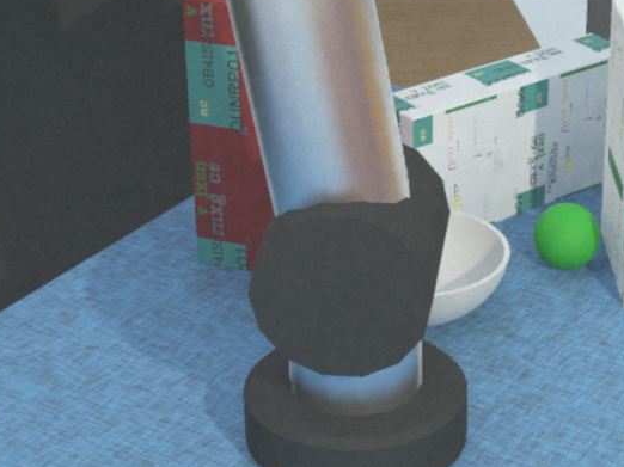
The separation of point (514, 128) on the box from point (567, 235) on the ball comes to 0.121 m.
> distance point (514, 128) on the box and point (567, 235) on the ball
0.121 m
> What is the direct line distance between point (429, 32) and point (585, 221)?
2.076 m
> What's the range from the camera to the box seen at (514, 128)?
1.497 m
